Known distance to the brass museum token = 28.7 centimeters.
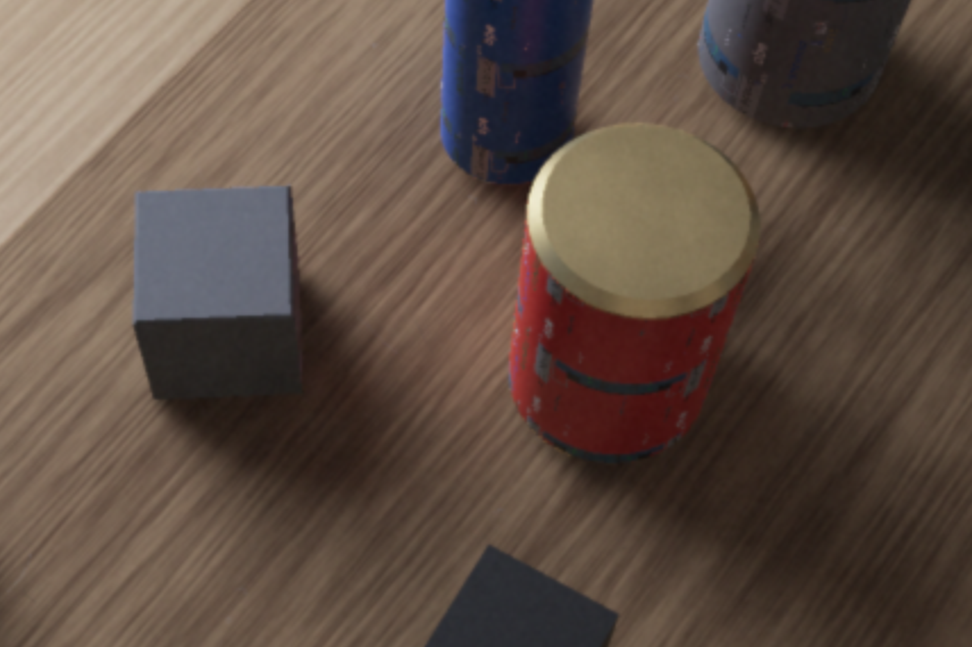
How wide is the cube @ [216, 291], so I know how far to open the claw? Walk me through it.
Distance from the camera ≈ 58.1 cm
Edges: (136, 295), (299, 289)
Span in the image = √((299 - 136)² + (295 - 289)²) = 163 px
Focal length ≈ 1670 px
Physical span = distance from the camera · span in the image / focal length = 58.1 · 163 / 1670 = 5.7 cm
